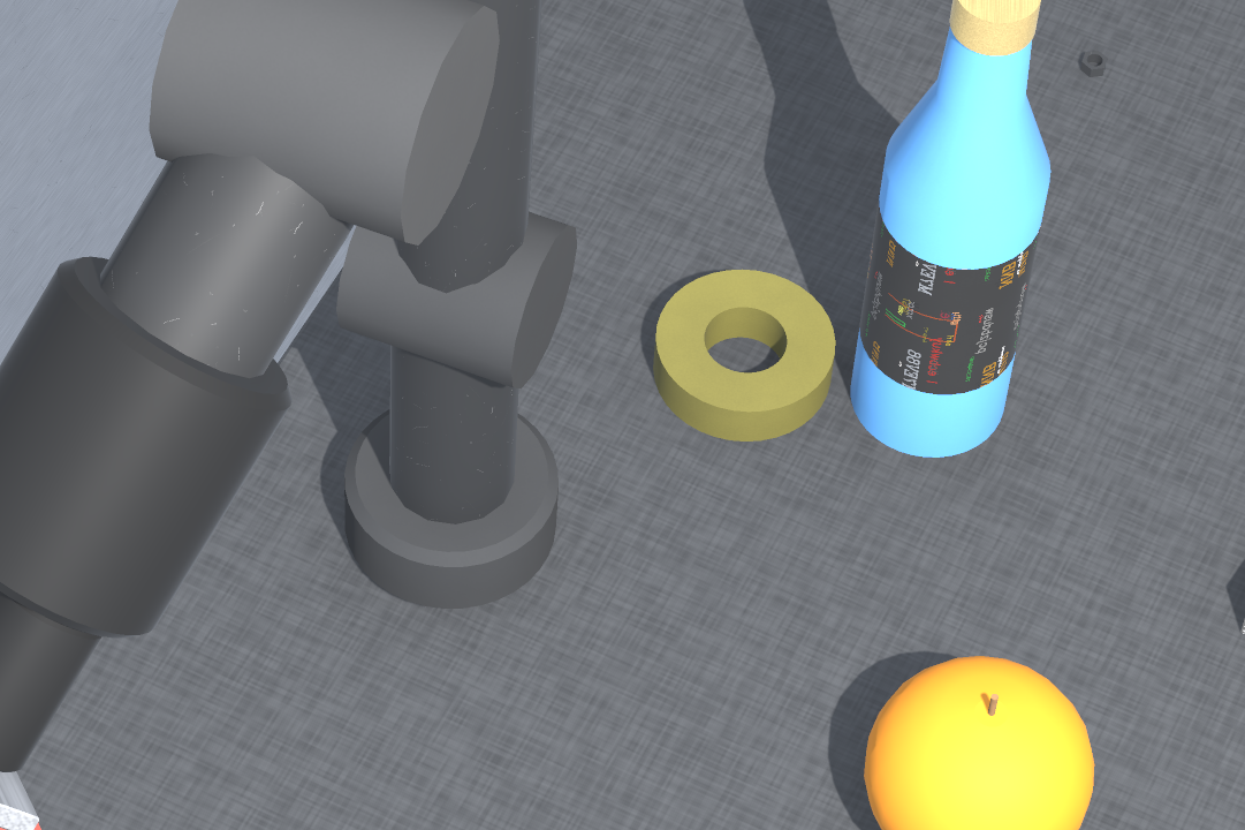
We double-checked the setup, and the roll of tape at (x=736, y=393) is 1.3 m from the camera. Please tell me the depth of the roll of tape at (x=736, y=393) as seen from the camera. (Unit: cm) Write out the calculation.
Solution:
Depth ≈ 130.0 cm (your figure)
No estimate is needed, so the answer is 130.0 cm.
